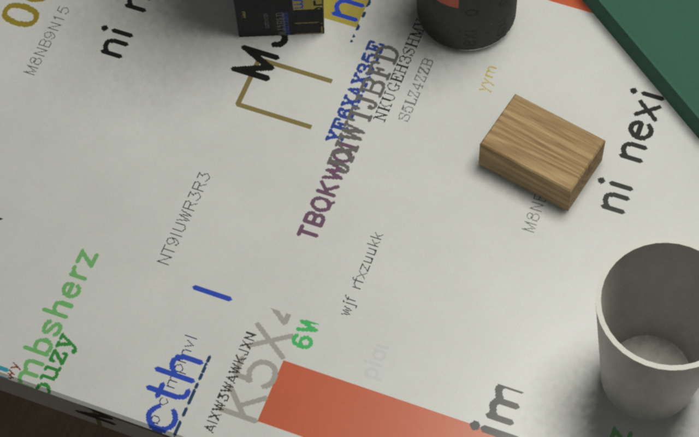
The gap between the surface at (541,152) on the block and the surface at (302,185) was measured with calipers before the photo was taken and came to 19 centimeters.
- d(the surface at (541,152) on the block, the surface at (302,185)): 19 centimeters
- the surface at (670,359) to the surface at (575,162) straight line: 16.9 centimeters
